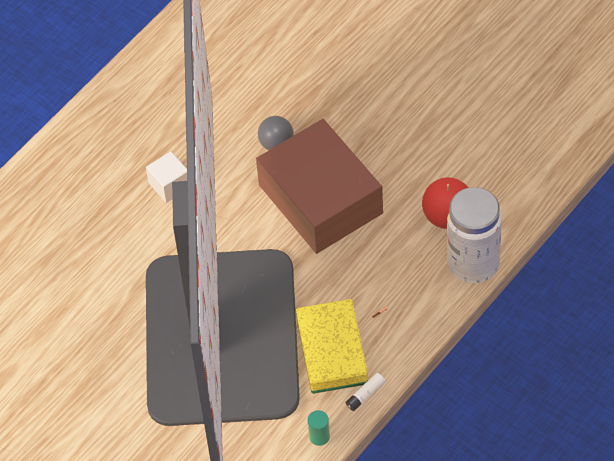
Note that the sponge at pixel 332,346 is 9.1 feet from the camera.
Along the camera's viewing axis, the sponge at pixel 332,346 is 9.1 feet out.
